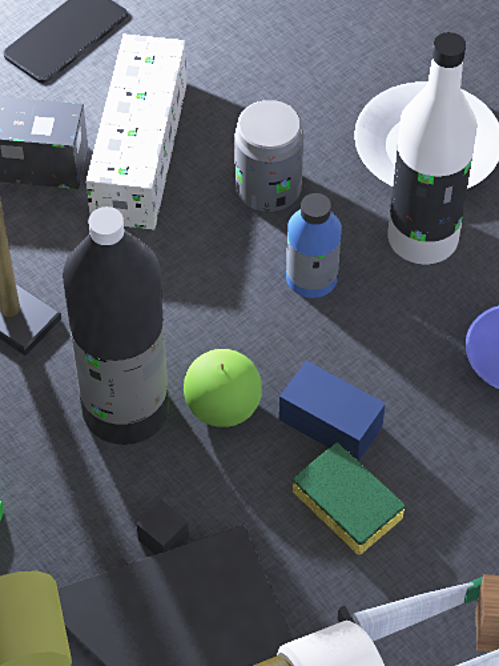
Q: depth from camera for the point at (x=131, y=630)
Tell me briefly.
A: Its depth is about 159.6 centimeters.
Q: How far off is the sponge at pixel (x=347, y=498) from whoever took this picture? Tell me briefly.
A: It's about 166.6 centimeters away.
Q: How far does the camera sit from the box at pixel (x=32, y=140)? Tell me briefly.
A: It's about 184.6 centimeters away.
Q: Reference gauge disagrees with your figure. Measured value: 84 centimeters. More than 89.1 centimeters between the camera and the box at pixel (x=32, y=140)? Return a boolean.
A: false
